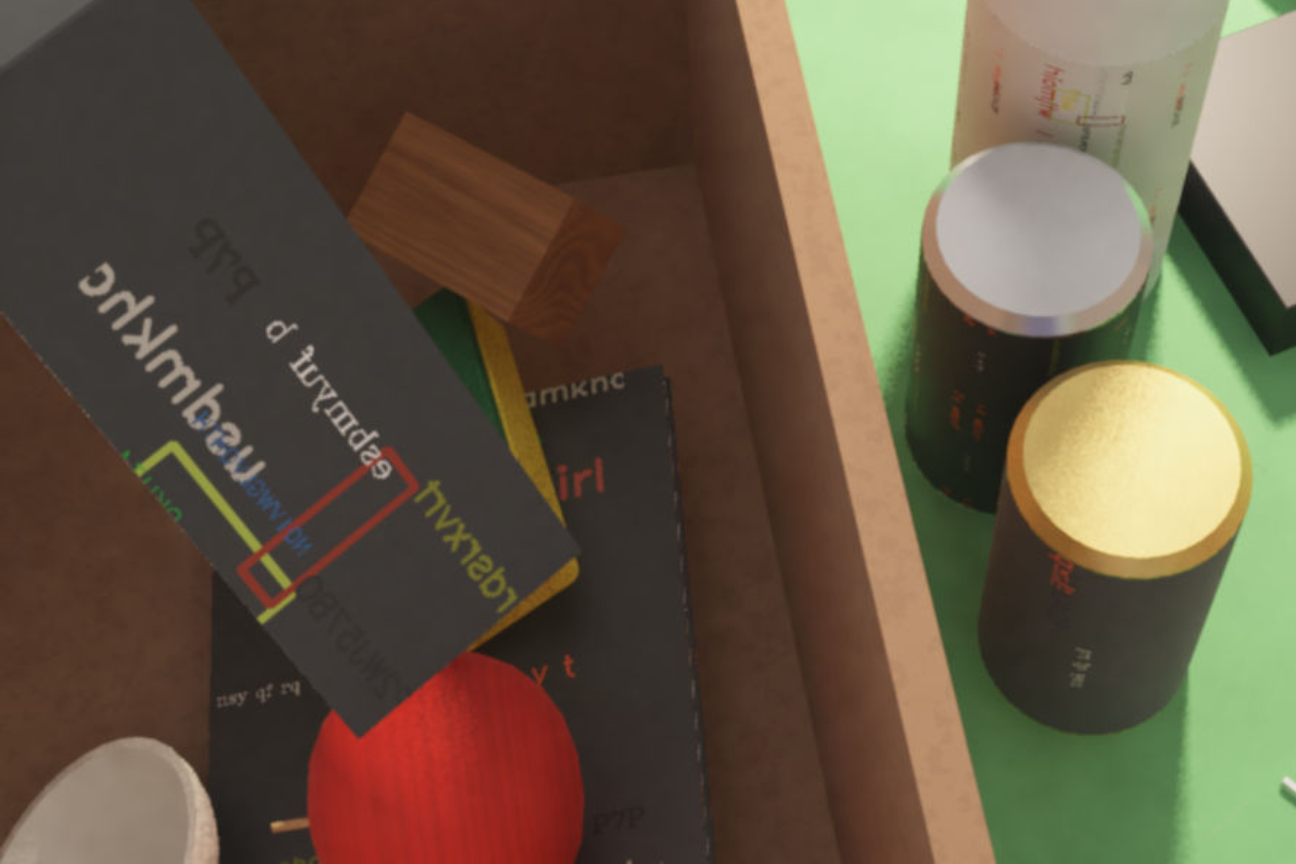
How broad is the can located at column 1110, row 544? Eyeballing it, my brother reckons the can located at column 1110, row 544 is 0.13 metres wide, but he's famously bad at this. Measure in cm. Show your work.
Distance from the camera: about 65.5 cm
Opposite edges: (997, 511), (1220, 585)
Apparent size = sqrt((1220 - 997)^2 + (585 - 511)^2) = 235 px
Focal length: about 2400 px
Real size = distance from the camera * apparent size / focal length = 65.5 * 235 / 2400 = 6.4 cm
